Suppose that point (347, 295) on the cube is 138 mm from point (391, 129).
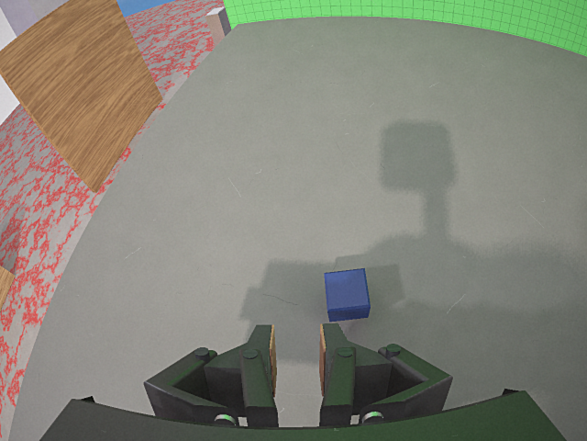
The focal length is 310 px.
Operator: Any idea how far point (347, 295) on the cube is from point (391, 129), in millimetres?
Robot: 138
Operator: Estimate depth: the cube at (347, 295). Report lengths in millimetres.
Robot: 132
